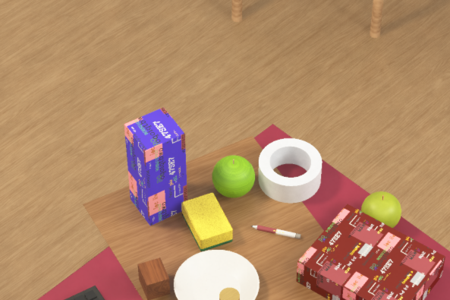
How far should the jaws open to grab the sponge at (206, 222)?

approximately 0.07 meters

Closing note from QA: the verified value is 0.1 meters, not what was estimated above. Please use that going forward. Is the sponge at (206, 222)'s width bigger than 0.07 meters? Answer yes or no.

yes

